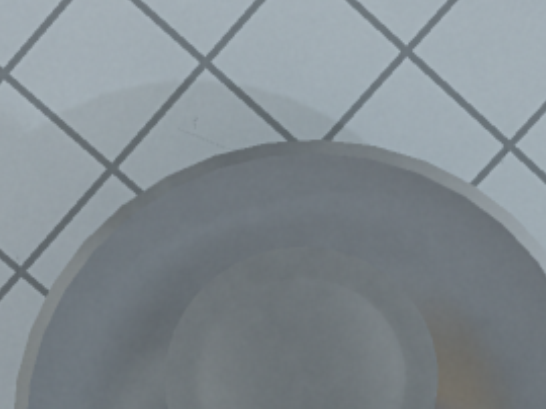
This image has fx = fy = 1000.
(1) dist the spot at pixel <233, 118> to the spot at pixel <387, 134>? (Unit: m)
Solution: 0.04
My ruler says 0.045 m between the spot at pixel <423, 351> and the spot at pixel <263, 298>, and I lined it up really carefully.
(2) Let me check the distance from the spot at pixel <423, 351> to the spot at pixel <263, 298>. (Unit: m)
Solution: 0.045
